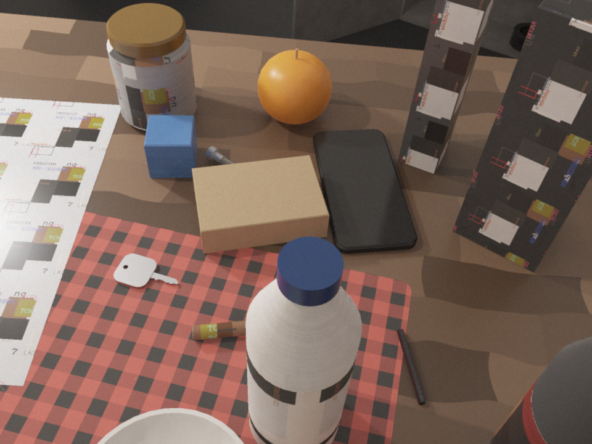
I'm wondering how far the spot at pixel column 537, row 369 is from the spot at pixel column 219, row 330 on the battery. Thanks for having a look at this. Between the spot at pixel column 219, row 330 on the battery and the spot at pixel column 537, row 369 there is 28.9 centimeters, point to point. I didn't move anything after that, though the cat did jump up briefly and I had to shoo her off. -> 28.9 centimeters
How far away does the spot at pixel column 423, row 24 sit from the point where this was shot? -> 270.7 centimeters
